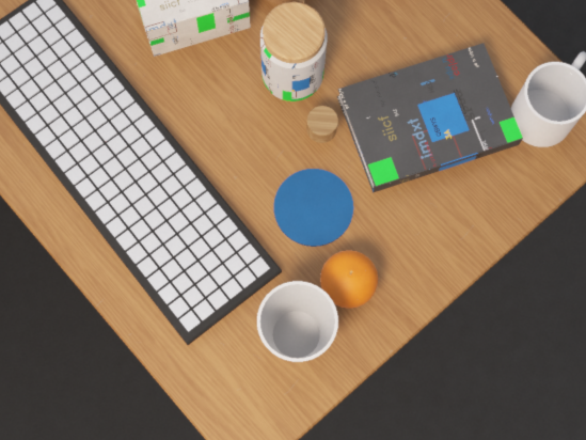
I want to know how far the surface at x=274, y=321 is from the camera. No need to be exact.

Close to 119 cm.

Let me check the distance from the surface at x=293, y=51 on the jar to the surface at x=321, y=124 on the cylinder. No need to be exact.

It comes to 11 cm.

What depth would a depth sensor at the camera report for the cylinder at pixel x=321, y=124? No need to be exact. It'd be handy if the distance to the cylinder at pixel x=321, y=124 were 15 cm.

Roughly 123 cm.

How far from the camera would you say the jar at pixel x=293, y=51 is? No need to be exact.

The jar at pixel x=293, y=51 sits about 115 cm away.

